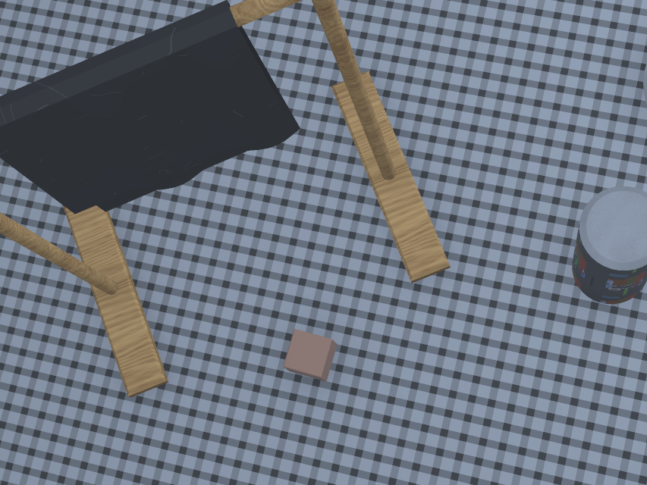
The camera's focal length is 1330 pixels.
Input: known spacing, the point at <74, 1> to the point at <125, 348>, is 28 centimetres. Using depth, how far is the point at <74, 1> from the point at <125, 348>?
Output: 28 centimetres.
